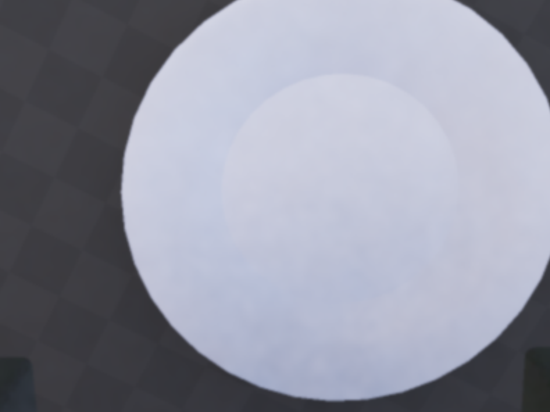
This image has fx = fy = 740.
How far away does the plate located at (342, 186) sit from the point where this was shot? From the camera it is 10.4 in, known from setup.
10.4 in
